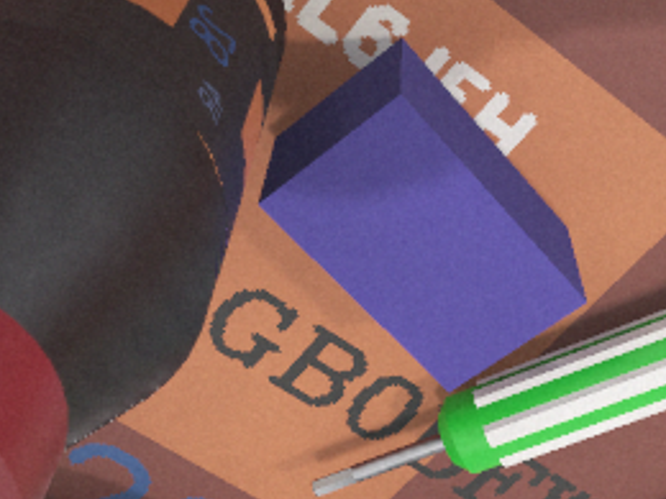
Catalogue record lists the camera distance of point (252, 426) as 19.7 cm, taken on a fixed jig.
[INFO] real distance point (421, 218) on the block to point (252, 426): 6.6 cm
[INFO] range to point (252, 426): 19.7 cm
